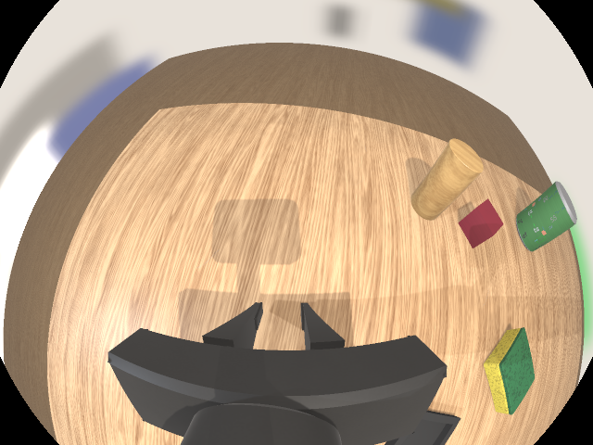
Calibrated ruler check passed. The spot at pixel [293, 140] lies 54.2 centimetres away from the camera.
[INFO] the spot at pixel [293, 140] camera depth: 54.2 centimetres
